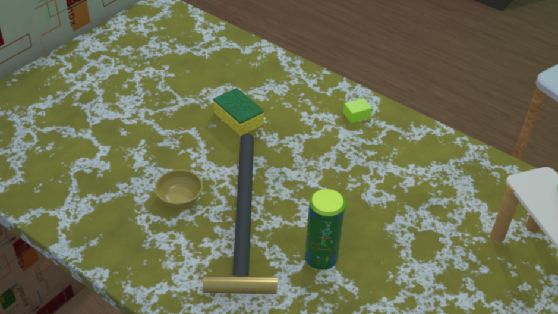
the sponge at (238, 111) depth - 1.344 m
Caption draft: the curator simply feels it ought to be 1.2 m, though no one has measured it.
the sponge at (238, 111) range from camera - 1.344 m
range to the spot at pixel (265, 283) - 1.077 m
